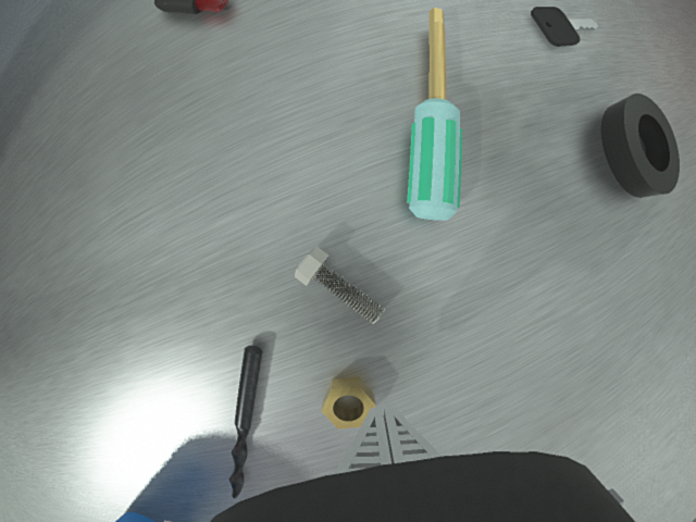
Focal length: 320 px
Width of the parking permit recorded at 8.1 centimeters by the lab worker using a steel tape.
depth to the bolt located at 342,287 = 11.5 centimeters.
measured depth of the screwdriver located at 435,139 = 10.4 centimeters.
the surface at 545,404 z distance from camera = 12.8 centimeters.
